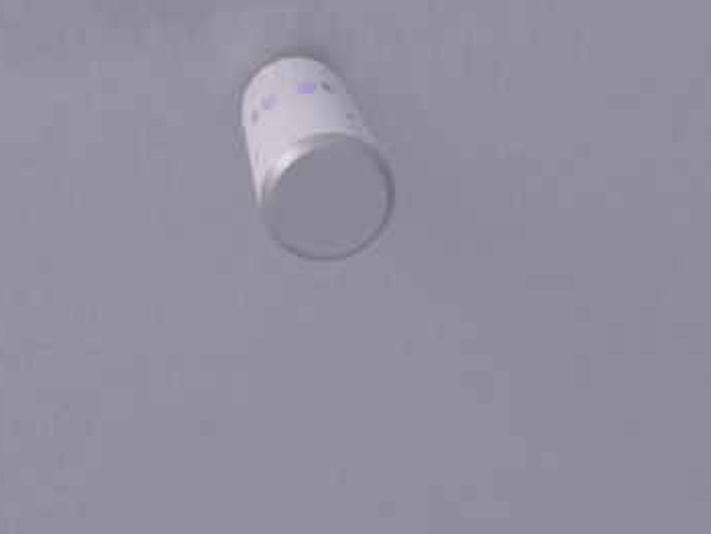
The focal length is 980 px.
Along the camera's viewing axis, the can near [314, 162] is 0.372m out.
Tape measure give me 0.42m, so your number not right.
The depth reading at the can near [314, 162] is 0.42m.
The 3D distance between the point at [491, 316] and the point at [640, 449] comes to 0.158m.
